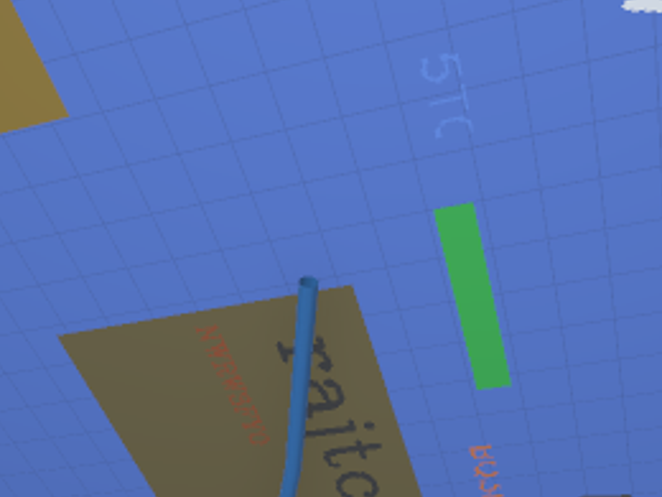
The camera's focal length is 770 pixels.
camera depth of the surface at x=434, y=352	168 millimeters.
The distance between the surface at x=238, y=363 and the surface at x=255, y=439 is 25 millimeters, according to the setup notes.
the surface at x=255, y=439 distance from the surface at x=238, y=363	25 millimeters.
